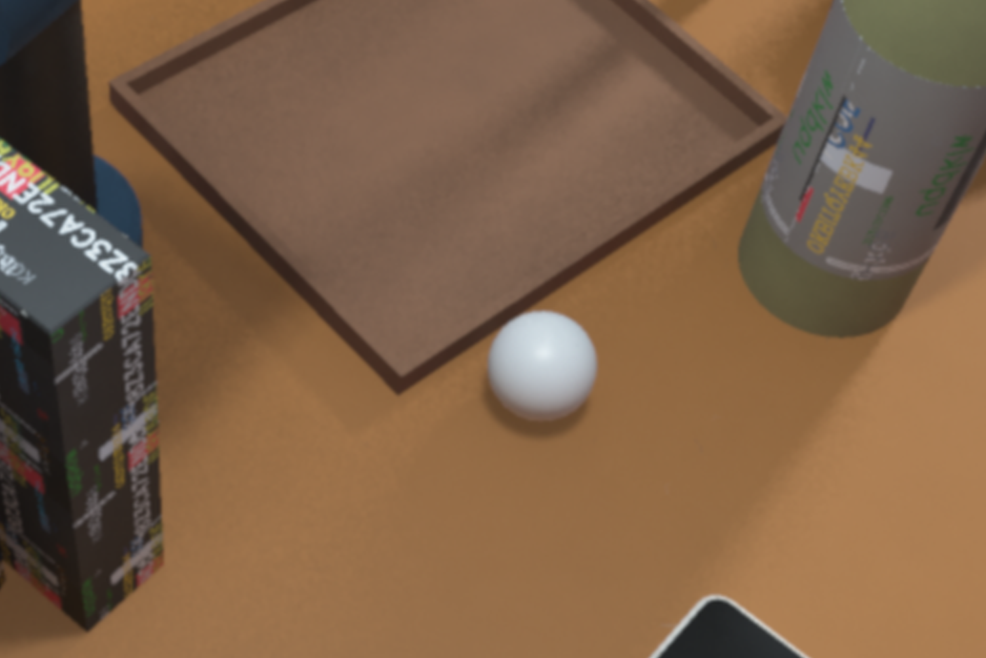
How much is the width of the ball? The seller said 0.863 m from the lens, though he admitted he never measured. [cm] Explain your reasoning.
Distance from the camera ≈ 69.4 cm
Edge pixels: (488, 365), (596, 365)
Size in the image = 596 - 488 = 108 px
Focal length ≈ 1800 px
True size = distance from the camera * size in the image / focal length = 69.4 * 108 / 1800 = 4.2 cm
